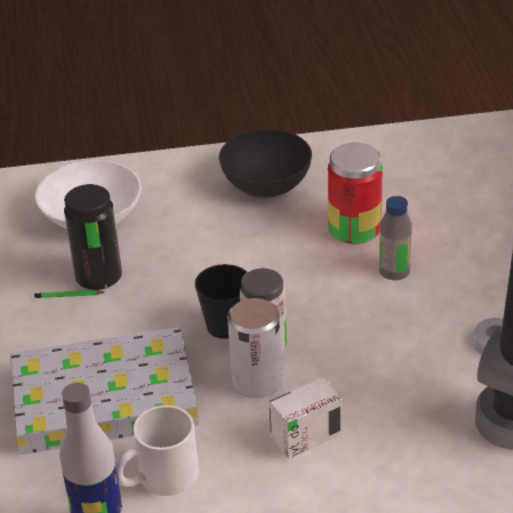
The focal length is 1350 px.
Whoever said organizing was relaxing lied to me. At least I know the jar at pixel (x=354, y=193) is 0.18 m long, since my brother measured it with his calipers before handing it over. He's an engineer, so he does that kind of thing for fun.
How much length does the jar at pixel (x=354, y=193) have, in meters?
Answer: Along its longest axis, the jar at pixel (x=354, y=193) measures 0.18 m.
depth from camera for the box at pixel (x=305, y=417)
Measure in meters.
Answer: The distance from the camera to the box at pixel (x=305, y=417) is 2 m.
